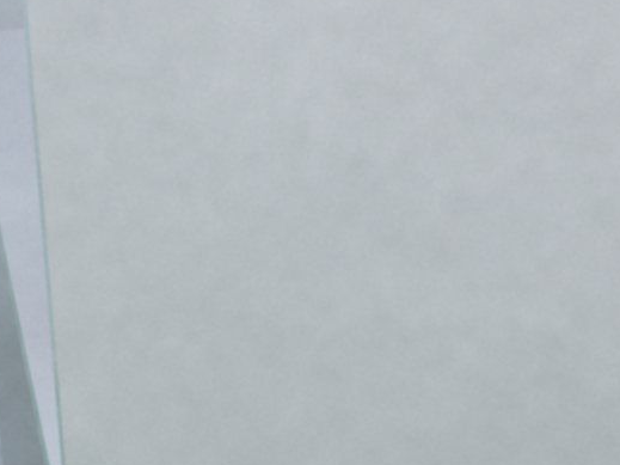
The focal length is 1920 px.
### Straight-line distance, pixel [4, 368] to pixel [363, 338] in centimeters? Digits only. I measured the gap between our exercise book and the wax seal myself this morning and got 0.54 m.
54.2

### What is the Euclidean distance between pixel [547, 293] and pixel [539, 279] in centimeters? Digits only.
0.5

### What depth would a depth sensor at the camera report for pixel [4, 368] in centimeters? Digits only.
102.8

